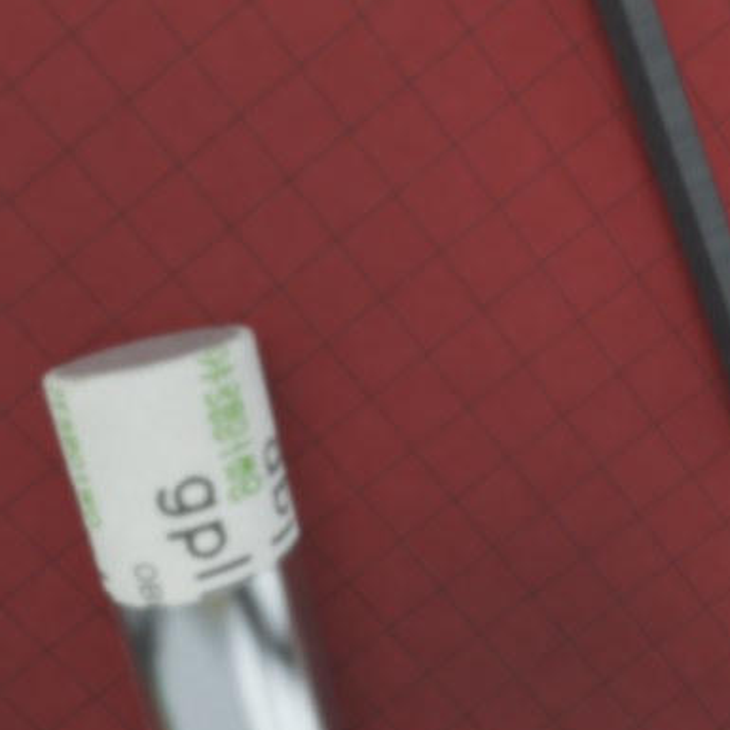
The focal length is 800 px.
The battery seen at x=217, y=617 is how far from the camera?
About 0.078 m.
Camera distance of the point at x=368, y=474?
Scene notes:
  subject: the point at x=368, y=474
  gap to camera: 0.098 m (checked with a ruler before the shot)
0.098 m.
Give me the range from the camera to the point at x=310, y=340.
About 0.094 m.
